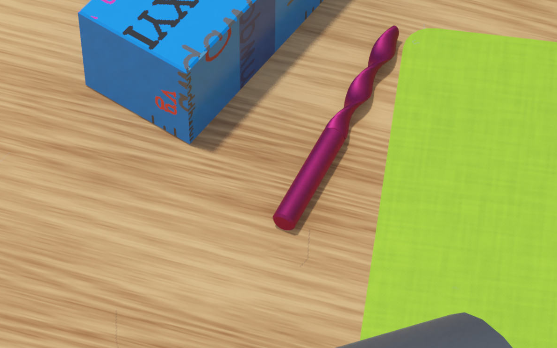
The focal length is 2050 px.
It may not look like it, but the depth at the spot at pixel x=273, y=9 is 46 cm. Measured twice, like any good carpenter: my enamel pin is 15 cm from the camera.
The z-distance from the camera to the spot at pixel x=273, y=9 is 46 cm.
